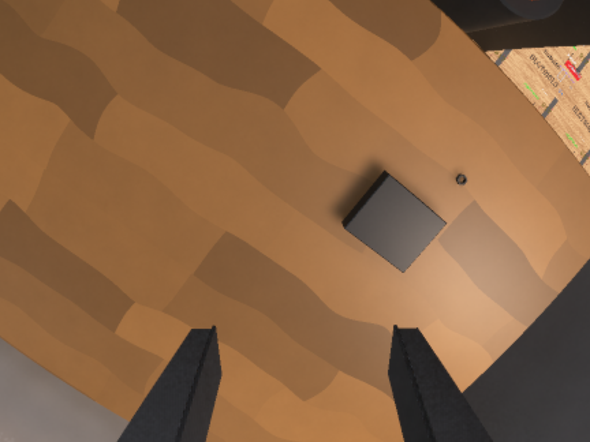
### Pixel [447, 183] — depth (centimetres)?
40.5

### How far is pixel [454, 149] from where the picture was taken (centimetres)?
39.5

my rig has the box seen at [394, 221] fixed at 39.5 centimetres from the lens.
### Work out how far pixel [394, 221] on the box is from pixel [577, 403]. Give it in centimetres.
52.3

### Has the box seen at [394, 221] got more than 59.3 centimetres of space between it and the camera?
no

